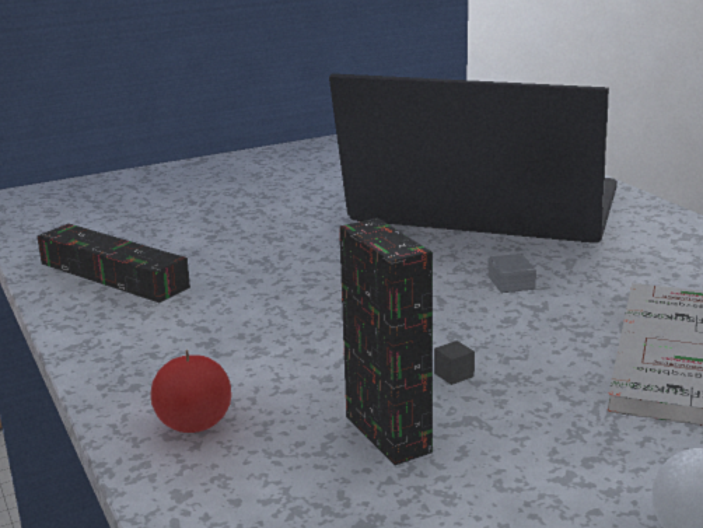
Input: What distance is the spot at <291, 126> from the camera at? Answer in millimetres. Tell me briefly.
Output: The spot at <291, 126> sits about 1660 millimeters away.
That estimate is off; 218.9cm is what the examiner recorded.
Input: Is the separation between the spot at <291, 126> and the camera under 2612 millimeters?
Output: yep
